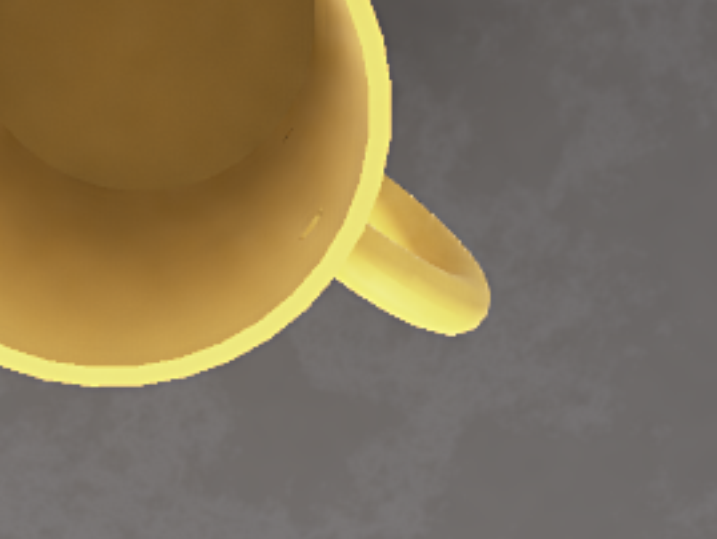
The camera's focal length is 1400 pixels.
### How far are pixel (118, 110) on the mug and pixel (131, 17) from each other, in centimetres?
Estimated: 2cm.

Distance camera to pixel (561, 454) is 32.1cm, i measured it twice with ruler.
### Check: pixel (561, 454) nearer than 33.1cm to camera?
Yes

